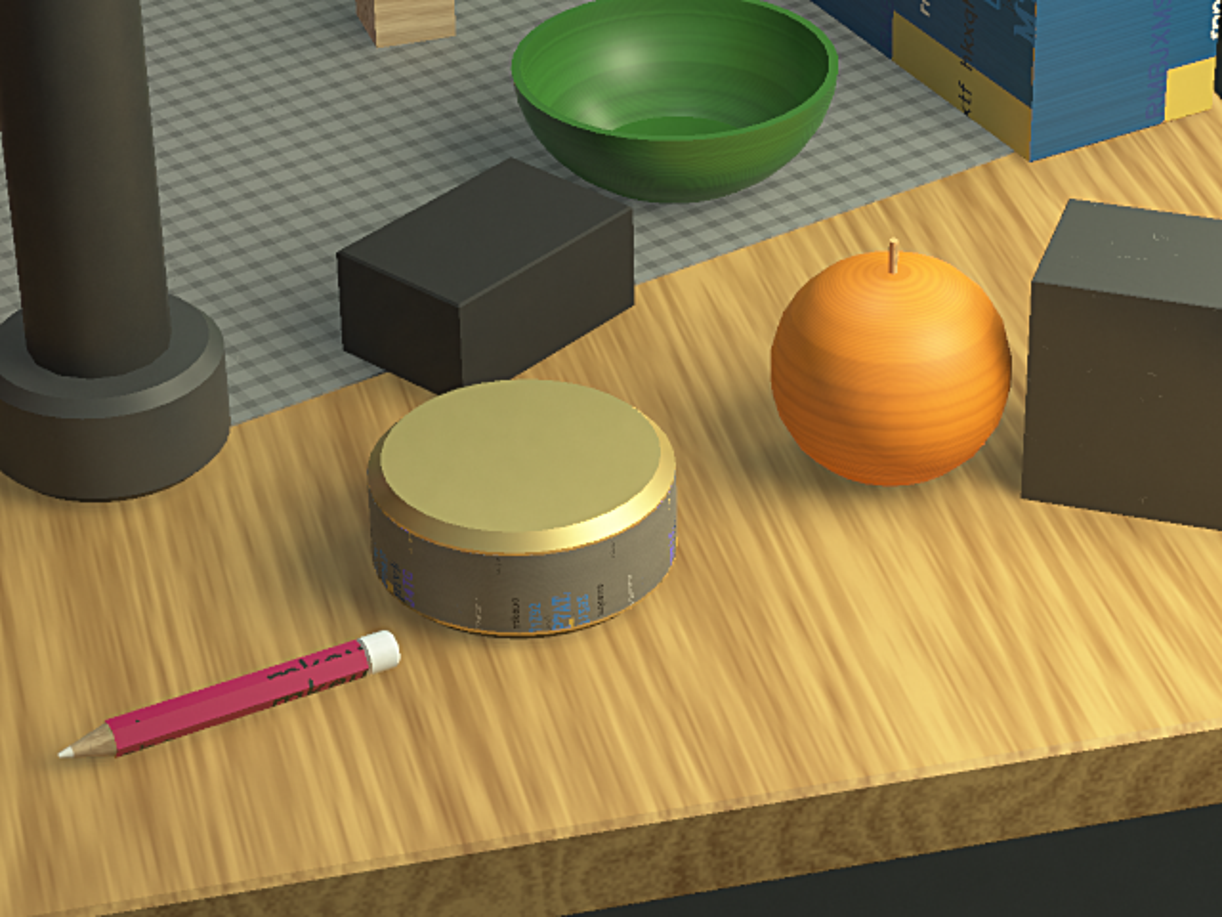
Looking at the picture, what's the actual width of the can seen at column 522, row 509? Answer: 8.3 centimeters
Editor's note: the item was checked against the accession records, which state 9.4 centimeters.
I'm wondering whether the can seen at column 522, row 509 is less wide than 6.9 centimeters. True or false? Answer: false
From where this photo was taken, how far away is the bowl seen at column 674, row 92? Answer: 144 centimeters
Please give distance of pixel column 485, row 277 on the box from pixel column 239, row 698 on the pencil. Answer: 20.3 centimeters
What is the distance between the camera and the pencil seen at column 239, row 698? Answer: 112.8 centimeters
